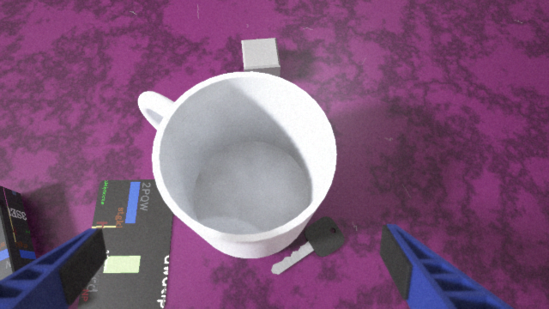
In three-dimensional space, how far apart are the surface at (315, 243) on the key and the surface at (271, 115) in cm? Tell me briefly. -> About 9.1 centimeters, straight-line.
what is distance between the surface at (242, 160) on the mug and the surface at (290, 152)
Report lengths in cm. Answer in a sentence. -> My estimate is 3.6 centimeters.
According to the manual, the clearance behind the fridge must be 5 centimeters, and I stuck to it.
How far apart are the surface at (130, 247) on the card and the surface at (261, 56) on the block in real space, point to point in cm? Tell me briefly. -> Roughly 16.4 centimeters in a straight line.
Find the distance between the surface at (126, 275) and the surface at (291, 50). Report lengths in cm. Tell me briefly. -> 21.5 centimeters or so.
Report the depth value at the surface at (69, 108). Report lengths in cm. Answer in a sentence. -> That's 26.1 centimeters.
